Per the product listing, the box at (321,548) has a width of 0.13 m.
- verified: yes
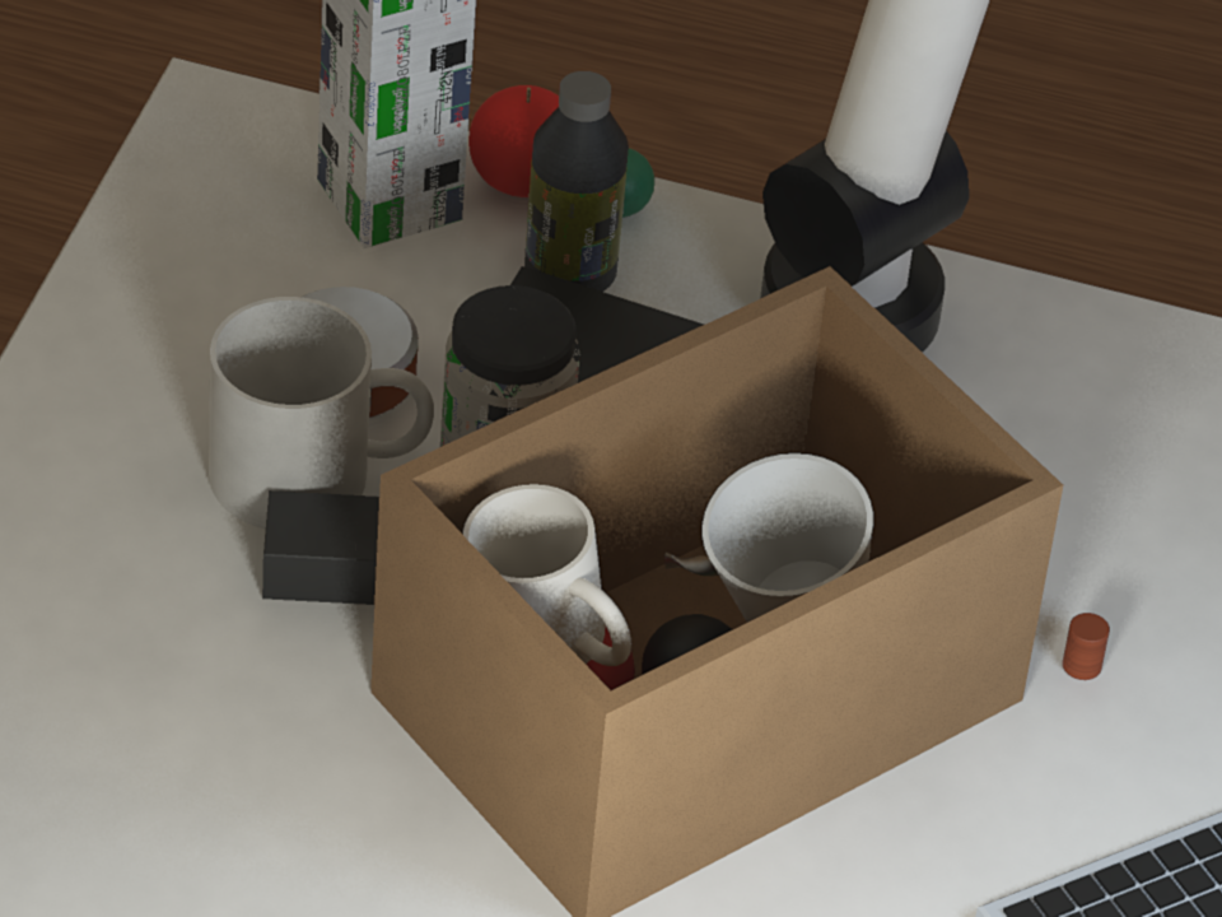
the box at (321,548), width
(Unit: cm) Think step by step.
True size = 13.0 cm (from the question)
Answer: 13.0 cm
